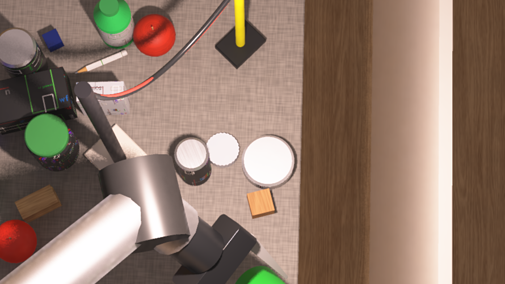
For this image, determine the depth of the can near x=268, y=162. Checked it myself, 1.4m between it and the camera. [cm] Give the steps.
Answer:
Distance from the camera ~ 140.0 cm (from the question)
No estimate is needed, so the answer is 140.0 cm.
